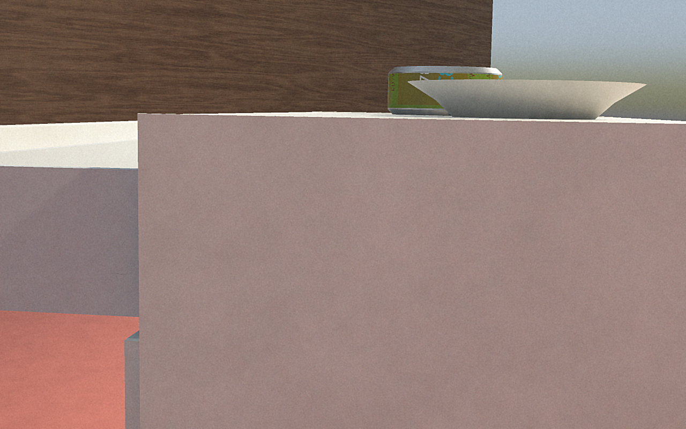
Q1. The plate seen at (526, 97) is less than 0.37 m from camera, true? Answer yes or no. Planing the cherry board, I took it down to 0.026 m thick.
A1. No.

